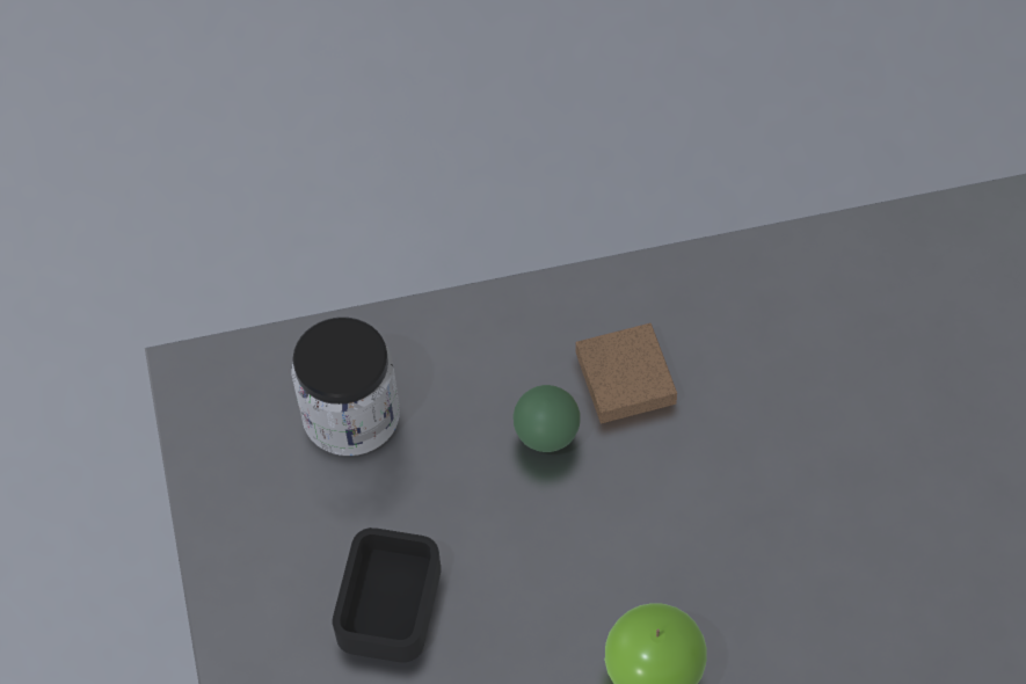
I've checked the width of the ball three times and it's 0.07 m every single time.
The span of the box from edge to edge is 0.09 m.
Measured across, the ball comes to 0.07 m.
